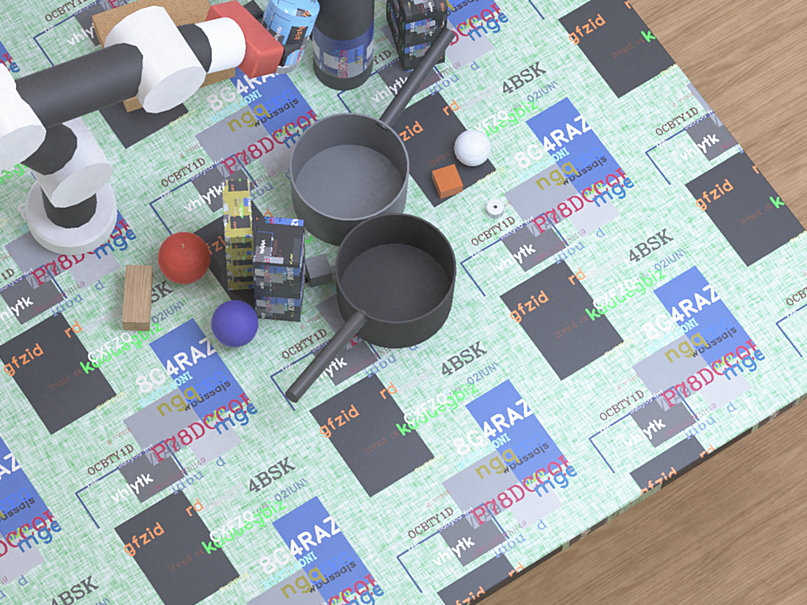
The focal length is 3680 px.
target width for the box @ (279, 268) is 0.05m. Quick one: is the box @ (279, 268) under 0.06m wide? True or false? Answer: false
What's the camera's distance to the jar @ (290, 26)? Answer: about 5.11m
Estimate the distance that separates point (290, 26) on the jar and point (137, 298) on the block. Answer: about 0.44m
